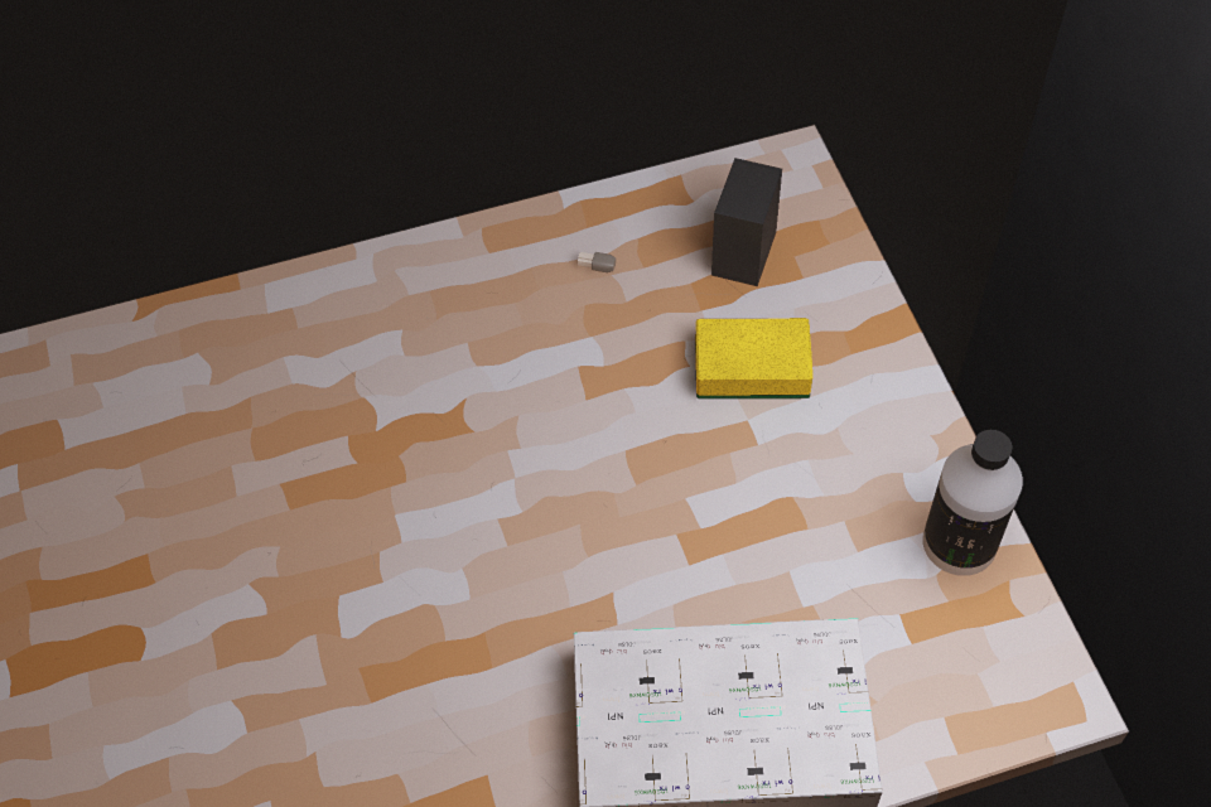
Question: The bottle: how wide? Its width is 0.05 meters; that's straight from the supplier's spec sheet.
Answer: 0.05 meters

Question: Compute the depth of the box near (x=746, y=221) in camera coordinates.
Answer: Around 1.16 meters

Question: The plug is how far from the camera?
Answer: Around 1.23 meters

